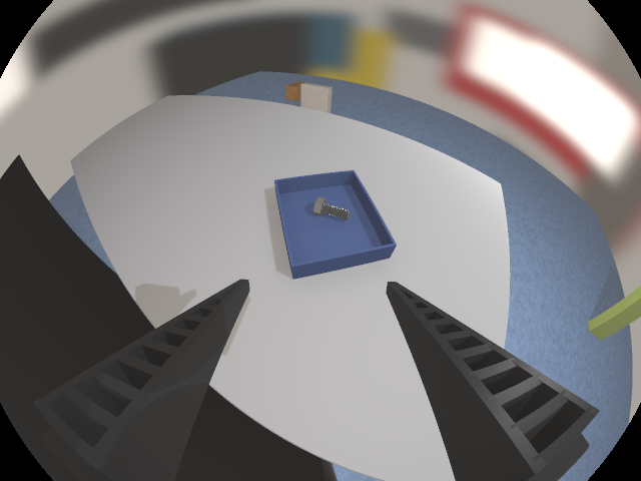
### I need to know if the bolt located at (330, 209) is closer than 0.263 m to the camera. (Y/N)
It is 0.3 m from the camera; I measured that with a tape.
N.

